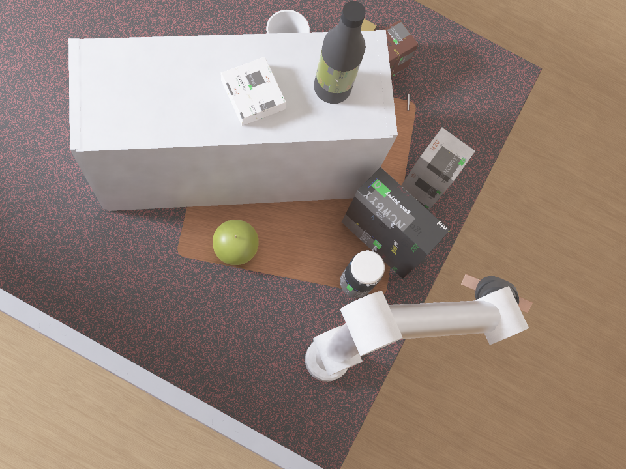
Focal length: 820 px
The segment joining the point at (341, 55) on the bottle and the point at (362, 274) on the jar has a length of 41.6 cm.
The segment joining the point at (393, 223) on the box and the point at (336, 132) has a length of 19.6 cm.
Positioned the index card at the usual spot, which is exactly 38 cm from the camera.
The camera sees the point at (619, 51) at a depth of 261 cm.
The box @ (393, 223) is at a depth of 136.1 cm.
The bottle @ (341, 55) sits 112.8 cm from the camera.
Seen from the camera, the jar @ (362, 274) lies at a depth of 139.6 cm.
